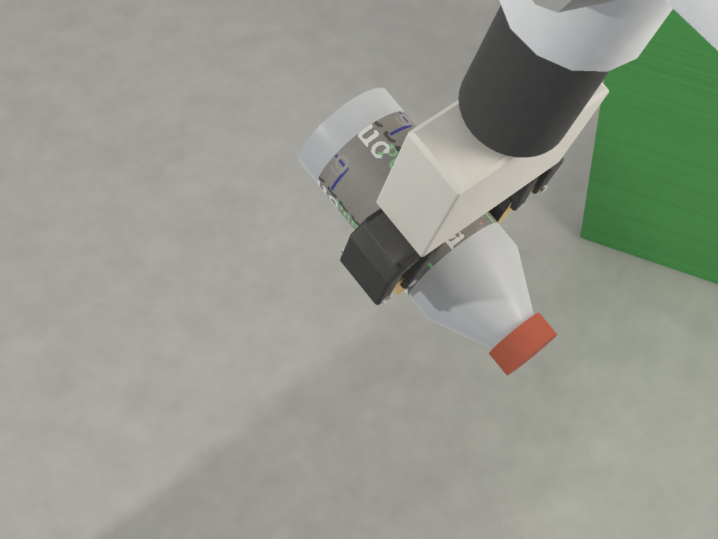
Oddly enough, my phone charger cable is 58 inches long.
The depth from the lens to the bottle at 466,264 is 22.5 inches.
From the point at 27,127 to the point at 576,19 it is 77.2 inches.
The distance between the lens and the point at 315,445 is 69.3 inches.
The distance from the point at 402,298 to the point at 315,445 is 11.7 inches.
